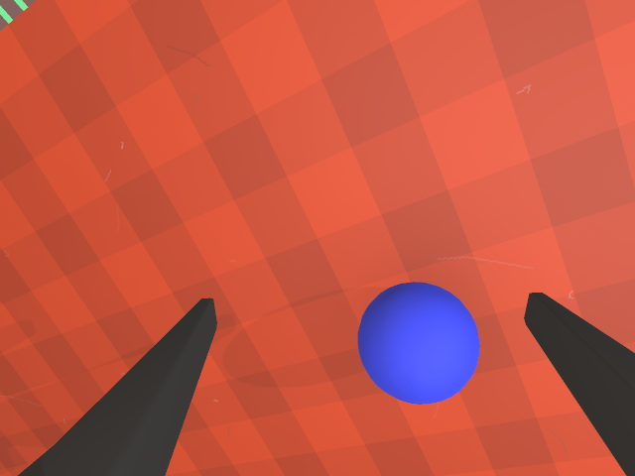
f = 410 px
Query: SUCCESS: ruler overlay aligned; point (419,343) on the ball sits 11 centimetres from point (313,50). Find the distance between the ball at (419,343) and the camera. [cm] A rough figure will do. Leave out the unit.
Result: 14
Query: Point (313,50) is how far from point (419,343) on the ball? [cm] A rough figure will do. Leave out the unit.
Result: 11
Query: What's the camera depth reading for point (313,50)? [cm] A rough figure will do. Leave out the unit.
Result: 15
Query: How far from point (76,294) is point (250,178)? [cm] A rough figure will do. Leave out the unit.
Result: 13
